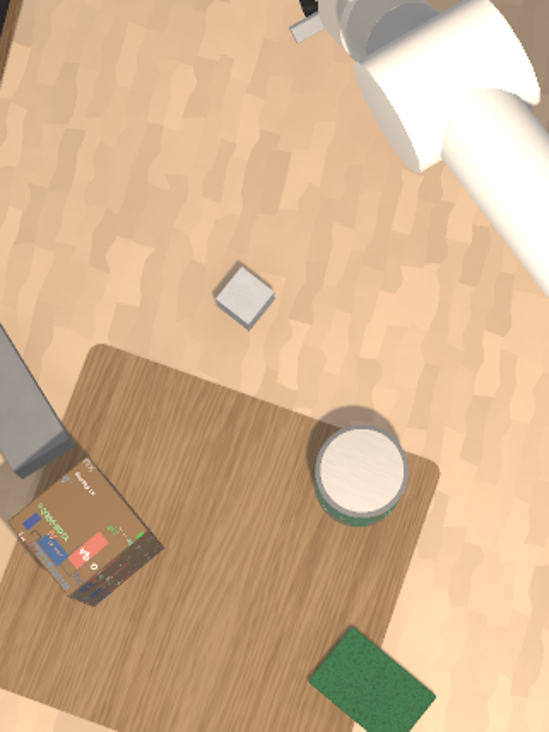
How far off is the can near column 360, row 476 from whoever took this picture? The can near column 360, row 476 sits about 1.679 meters away.
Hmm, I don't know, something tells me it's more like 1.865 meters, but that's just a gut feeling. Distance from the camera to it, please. The can near column 360, row 476 sits about 1.679 meters away.
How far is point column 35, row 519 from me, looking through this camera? Looks like 1.581 meters.
